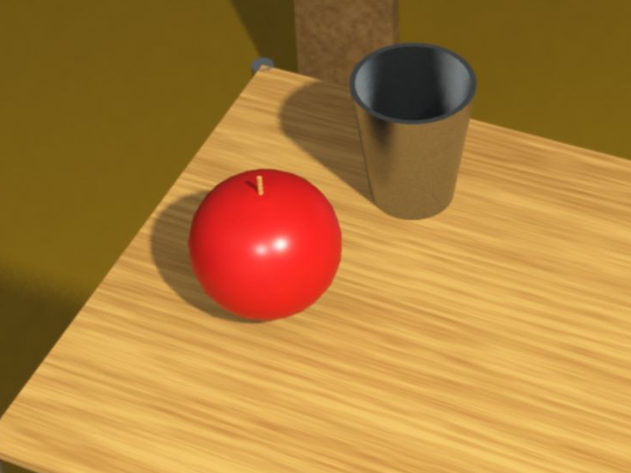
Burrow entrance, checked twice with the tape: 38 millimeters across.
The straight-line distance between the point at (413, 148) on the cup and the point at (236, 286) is 119 millimeters.
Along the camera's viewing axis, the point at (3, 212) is 2595 millimeters out.
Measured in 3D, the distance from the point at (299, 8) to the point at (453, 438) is 1822 millimeters.
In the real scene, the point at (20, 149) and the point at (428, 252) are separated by 1969 millimeters, point to point.
